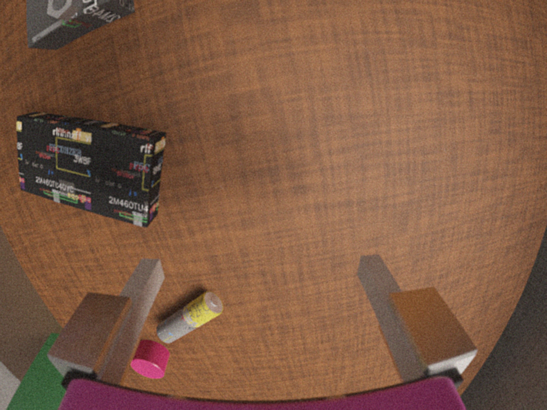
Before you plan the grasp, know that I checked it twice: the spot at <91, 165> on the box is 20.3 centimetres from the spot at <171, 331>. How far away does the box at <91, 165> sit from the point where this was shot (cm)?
19 centimetres.
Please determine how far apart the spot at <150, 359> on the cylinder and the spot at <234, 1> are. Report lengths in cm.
41.2 centimetres.
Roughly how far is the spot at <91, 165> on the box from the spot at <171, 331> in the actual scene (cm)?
20.3 centimetres.
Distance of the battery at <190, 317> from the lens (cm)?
26.4 centimetres.
